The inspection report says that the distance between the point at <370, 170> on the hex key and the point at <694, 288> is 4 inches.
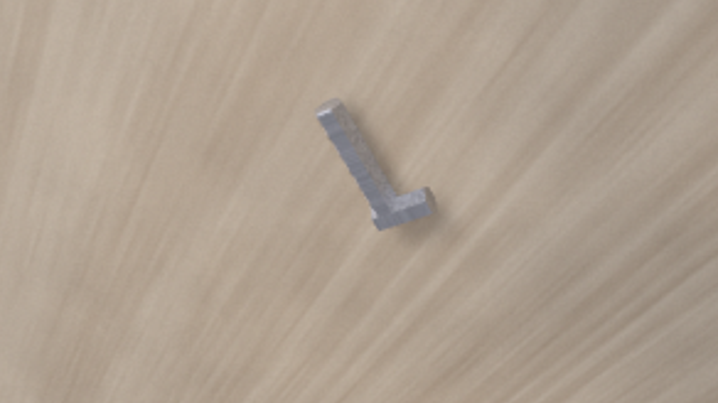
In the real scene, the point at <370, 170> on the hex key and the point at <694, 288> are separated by 4 inches, point to point.
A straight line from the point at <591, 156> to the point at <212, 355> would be 6 inches long.
